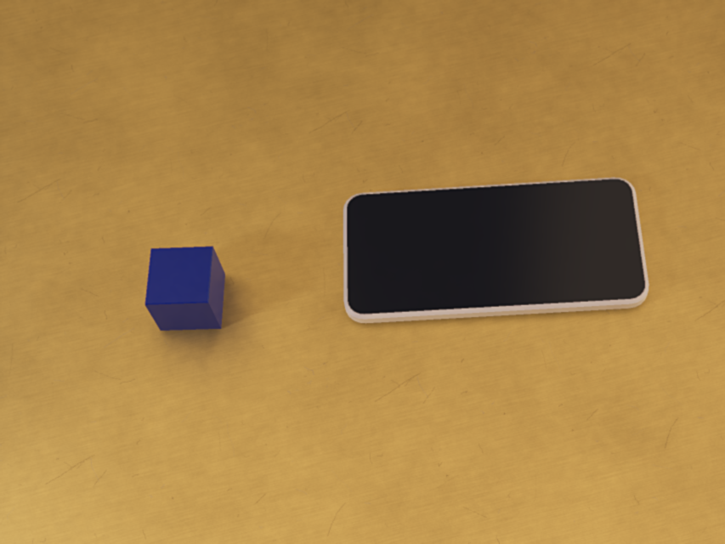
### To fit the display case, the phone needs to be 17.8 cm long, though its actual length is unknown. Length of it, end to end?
Somewhere around 15.5 cm.

